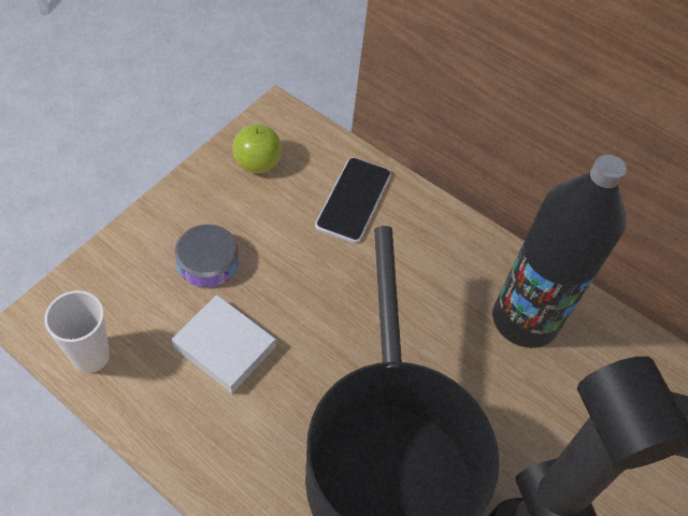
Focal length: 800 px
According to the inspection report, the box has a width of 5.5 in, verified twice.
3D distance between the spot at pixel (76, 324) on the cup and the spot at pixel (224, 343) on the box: 9.7 in
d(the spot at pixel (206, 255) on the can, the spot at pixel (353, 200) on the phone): 12.3 in
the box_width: 5.5 in
